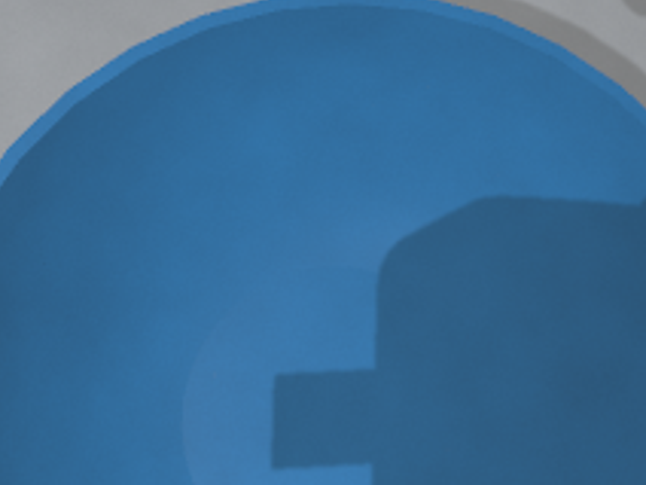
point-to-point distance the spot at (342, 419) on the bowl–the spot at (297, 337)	22 mm
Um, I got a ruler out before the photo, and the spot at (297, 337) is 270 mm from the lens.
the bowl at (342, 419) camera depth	269 mm
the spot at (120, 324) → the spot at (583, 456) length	110 mm
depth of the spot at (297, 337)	270 mm
